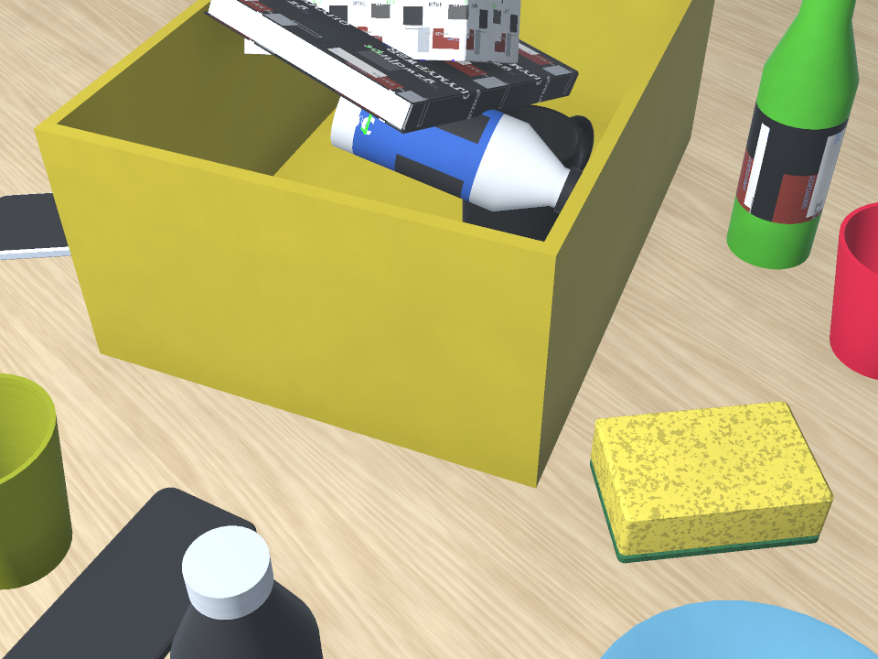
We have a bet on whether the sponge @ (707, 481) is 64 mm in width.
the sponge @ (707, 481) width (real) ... 81 mm
